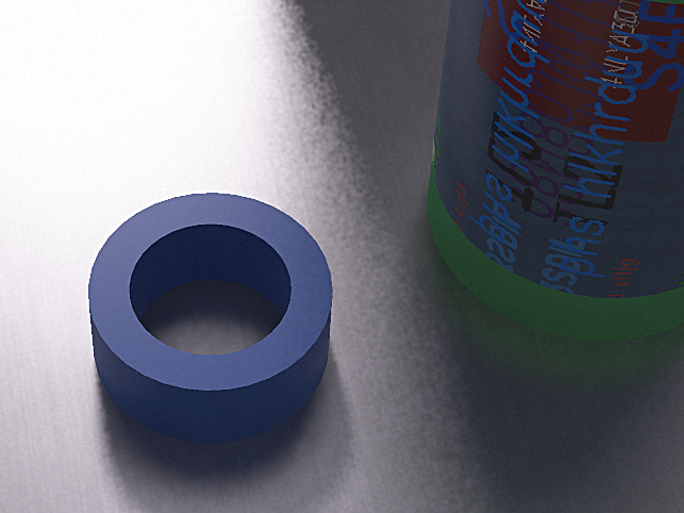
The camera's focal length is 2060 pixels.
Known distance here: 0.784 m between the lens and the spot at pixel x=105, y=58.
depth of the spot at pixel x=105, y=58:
0.784 m
